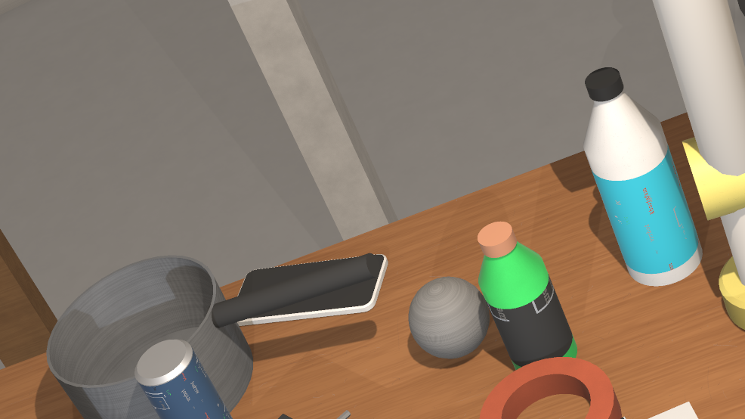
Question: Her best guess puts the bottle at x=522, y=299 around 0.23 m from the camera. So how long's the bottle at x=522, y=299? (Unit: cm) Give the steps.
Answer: Distance from the camera ≈ 136.6 cm
Opposite edges: (491, 223), (545, 358)
Apparent size = sqrt((545 - 491)^2 + (358 - 223)^2) = 145 px
Focal length ≈ 1640 px
Physical size = distance from the camera * apparent size / focal length = 136.6 * 145 / 1640 = 12.1 cm
